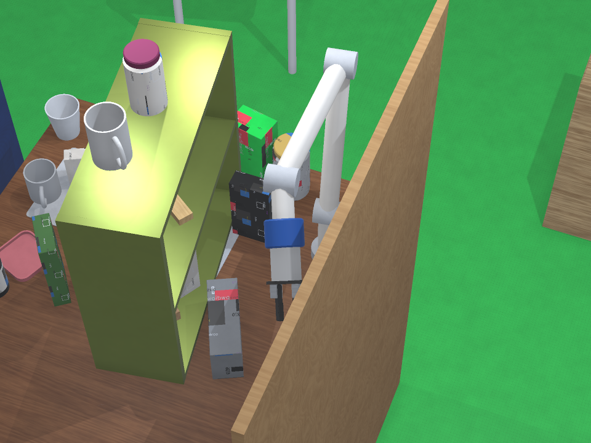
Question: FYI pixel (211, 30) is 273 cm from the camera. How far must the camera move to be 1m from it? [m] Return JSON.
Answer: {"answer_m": 1.73}

